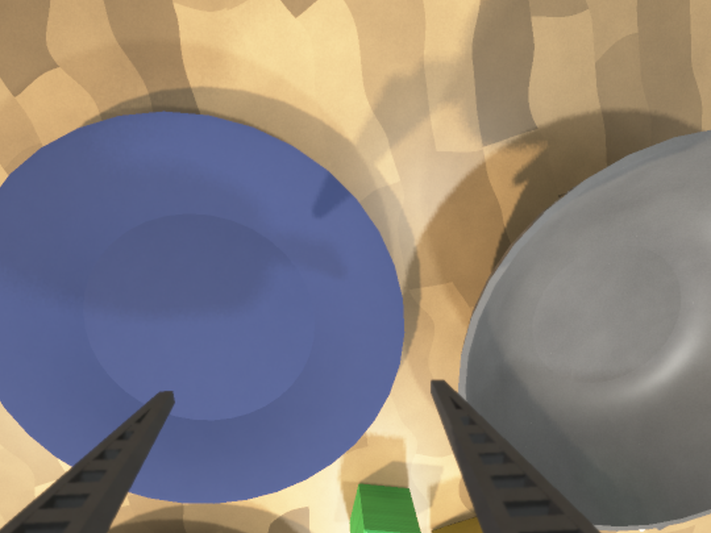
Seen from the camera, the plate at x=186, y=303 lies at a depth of 18.8 centimetres.
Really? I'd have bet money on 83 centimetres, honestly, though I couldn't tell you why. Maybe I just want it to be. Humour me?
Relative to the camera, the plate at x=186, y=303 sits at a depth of 18.8 centimetres.
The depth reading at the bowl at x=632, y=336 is 21.7 centimetres.
